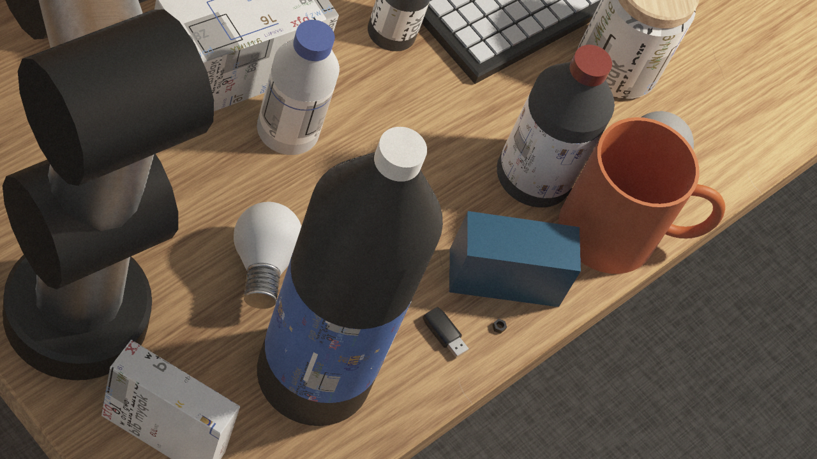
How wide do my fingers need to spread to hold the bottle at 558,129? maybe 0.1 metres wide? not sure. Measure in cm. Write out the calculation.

Distance from the camera ≈ 139.9 cm
Edge pixels: (523, 106), (597, 143)
Apparent span = √((597 - 523)² + (143 - 106)²) = 83 px
Focal length ≈ 1770 px
Actual span = distance from the camera × apparent span / focal length = 139.9 × 83 / 1770 = 6.6 cm
